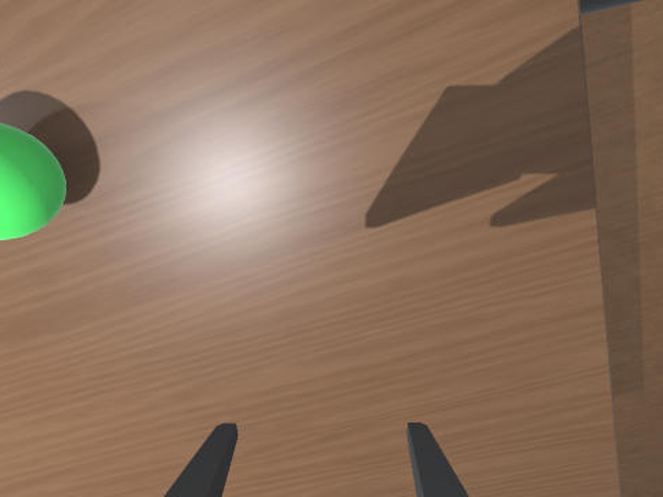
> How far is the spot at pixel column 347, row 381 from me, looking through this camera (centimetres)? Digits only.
26.3
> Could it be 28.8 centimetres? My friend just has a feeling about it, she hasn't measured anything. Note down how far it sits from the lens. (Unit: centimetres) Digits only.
26.3
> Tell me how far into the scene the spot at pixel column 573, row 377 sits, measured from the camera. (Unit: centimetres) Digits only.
25
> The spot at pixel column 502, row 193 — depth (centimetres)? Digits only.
19.6
